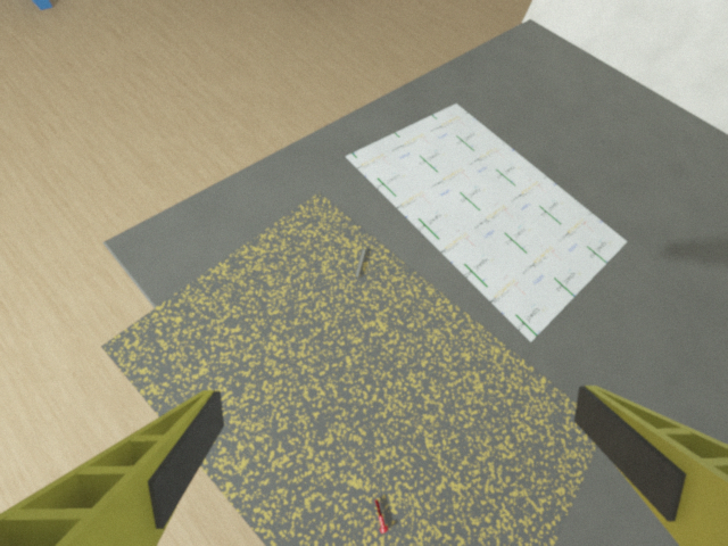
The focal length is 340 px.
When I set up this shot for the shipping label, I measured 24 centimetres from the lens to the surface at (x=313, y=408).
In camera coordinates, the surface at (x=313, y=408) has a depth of 24 centimetres.
